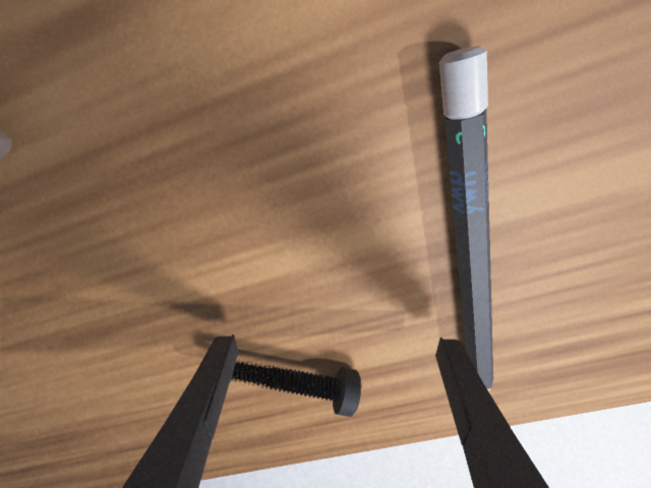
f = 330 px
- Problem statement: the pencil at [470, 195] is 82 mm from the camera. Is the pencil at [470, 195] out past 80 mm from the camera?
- yep
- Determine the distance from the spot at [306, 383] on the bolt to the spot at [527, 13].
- Measured point to point, the spot at [306, 383] on the bolt and the spot at [527, 13] are 121 mm apart.
